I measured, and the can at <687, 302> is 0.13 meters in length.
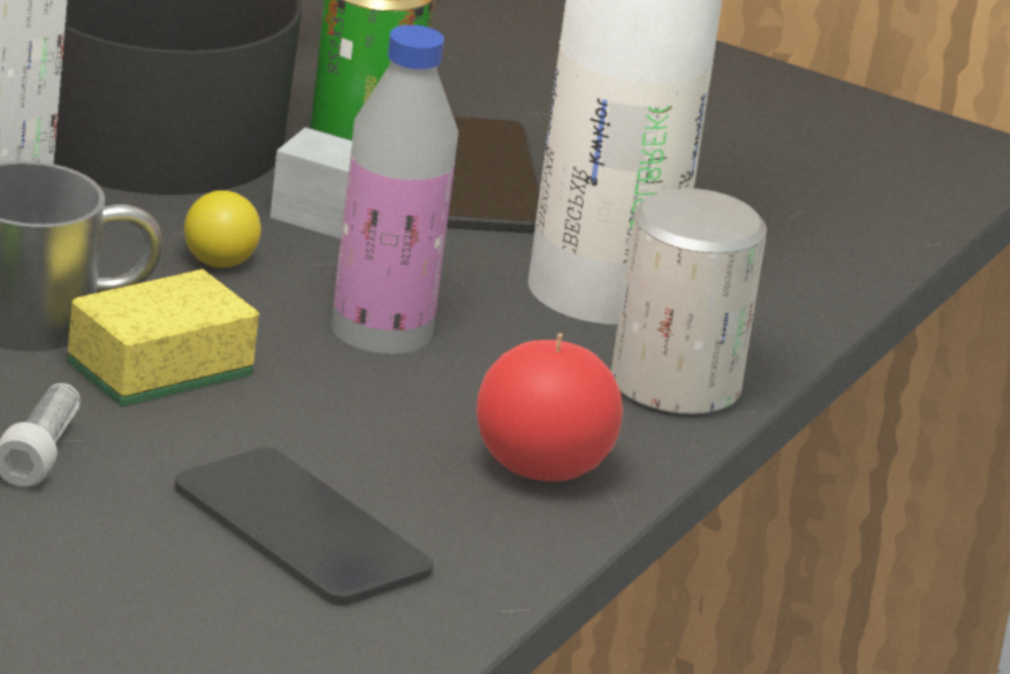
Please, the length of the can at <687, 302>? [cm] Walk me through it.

Physical size = 13.0 cm, as given
There's nothing to calculate: the length is 13.0 cm.
